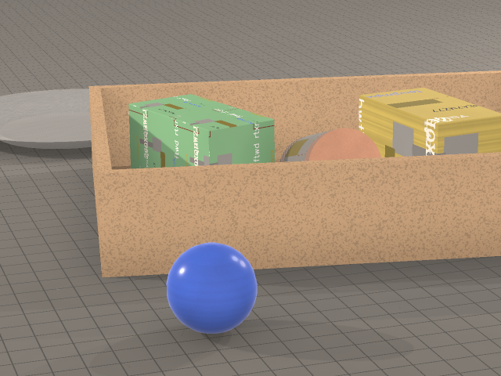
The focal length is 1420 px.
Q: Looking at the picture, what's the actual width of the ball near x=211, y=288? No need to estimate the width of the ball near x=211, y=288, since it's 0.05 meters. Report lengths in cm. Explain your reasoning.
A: Physical size = 5.0 cm (given)
No estimate is needed, so the answer is 5.0 cm.
